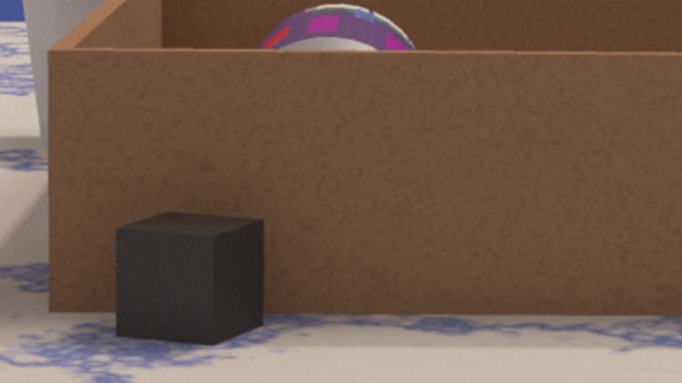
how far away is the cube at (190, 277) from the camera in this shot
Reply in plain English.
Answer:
Roughly 30.1 inches.
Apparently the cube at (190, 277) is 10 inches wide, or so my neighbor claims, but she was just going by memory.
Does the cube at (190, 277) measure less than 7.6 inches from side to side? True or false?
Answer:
true
